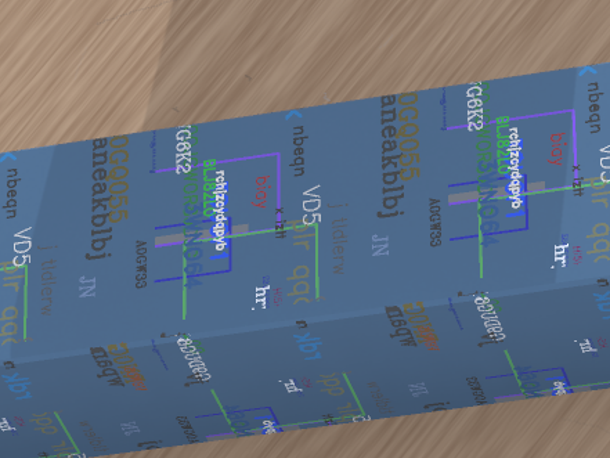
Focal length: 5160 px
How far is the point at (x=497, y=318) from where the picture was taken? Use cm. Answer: 93.8 centimeters.
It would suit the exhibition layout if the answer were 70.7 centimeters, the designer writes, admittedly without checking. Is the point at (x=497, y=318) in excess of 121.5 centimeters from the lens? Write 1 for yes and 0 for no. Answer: 0
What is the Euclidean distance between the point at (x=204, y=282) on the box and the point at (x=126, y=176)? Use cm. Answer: 3 centimeters.
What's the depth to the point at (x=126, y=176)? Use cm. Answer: 96.5 centimeters.
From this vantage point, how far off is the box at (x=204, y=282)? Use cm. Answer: 94.8 centimeters.
